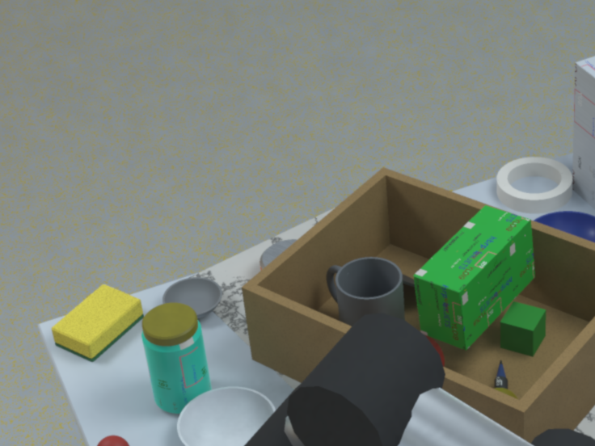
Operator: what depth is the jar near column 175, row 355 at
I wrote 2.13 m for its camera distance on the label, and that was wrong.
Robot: Approximately 1.74 m
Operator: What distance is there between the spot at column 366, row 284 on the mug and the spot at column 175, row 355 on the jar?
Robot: Approximately 0.29 m
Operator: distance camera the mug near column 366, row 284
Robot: Approximately 1.89 m
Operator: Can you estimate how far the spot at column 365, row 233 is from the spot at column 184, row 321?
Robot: Approximately 0.34 m
